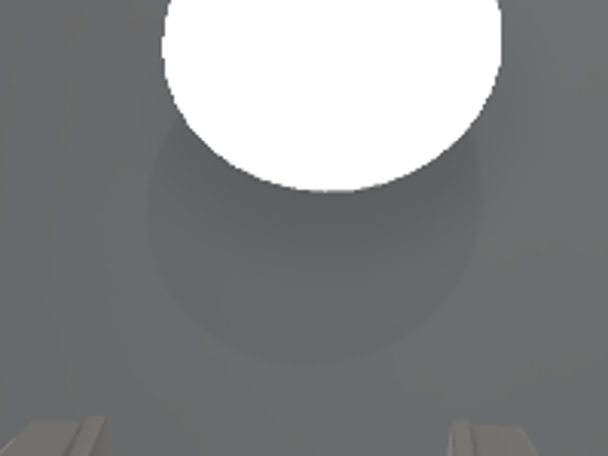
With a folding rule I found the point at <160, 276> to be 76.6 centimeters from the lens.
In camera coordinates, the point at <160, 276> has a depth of 76.6 centimeters.
